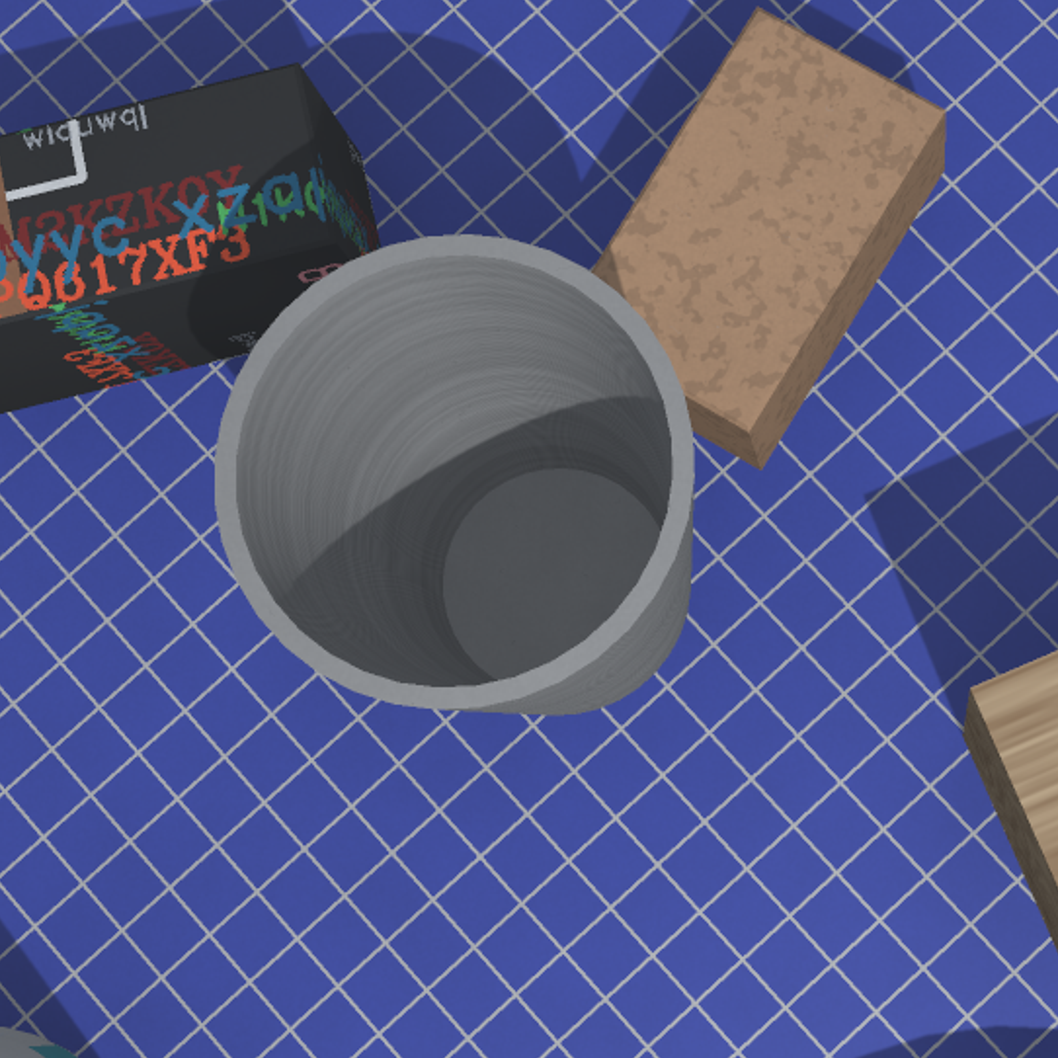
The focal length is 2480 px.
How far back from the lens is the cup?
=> 429mm
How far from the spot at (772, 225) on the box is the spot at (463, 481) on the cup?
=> 69mm
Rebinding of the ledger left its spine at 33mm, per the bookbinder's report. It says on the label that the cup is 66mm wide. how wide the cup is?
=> 66mm
